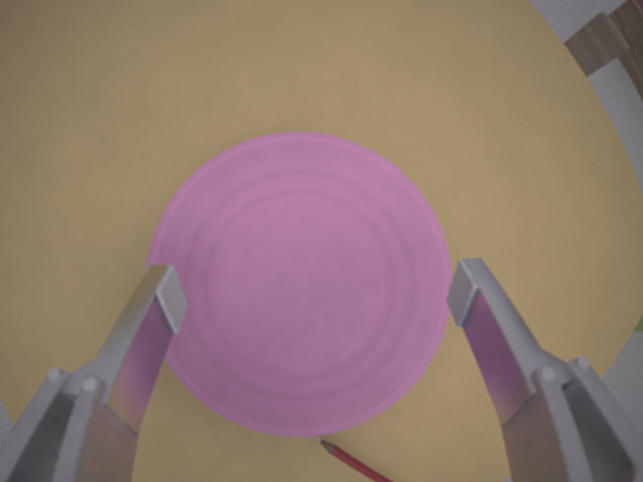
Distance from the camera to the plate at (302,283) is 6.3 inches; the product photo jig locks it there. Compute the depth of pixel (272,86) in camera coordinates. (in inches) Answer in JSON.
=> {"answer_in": 6.7}
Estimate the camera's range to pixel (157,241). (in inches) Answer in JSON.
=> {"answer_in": 5.5}
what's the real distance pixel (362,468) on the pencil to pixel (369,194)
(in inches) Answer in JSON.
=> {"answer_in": 6.2}
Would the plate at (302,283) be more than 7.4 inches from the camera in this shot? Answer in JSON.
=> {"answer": false}
